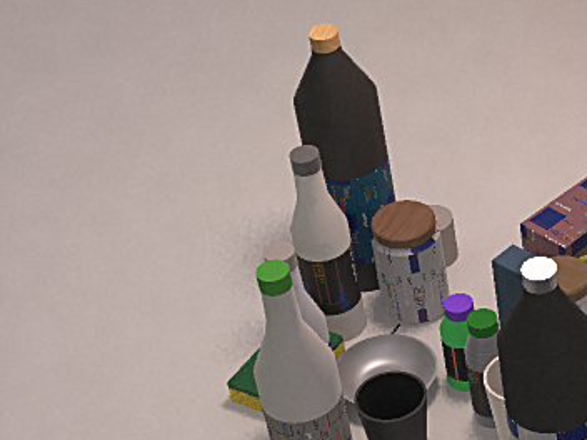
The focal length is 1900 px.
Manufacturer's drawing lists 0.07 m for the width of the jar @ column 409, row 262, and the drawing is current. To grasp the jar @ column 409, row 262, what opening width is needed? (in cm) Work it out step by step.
True size ≈ 7.0 cm (given)
There's nothing to calculate: the width is 7.0 cm.
